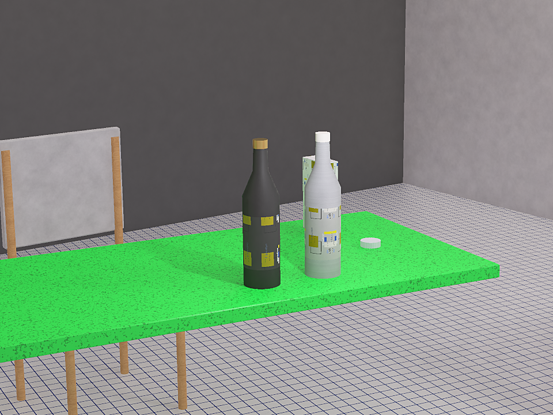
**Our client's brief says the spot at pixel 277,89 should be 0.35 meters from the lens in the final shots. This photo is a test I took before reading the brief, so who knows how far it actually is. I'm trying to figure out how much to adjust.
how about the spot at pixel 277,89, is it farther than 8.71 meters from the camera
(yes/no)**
No

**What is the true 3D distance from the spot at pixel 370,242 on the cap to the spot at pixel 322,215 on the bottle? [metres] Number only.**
0.29

